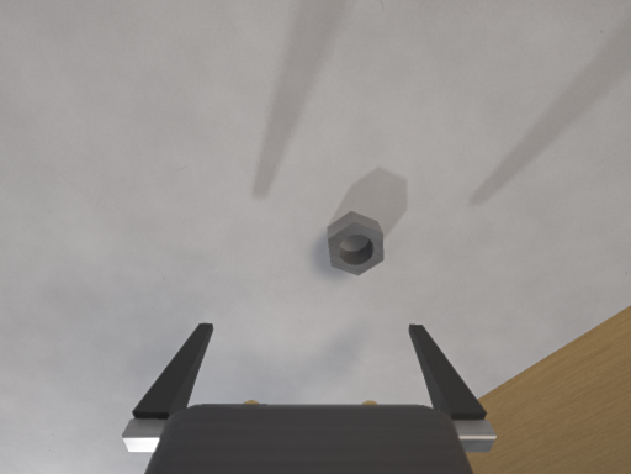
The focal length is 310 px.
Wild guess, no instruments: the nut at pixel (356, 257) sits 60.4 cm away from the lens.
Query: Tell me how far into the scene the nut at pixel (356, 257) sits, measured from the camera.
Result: approx. 15.5 cm
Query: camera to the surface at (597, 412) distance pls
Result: approx. 149.1 cm
